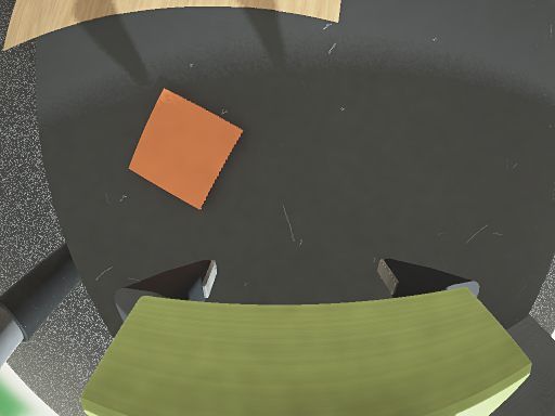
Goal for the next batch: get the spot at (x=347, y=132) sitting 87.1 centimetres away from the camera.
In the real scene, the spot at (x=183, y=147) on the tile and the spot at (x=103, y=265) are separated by 14.3 centimetres, point to point.
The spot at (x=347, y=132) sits 16.1 centimetres from the camera.
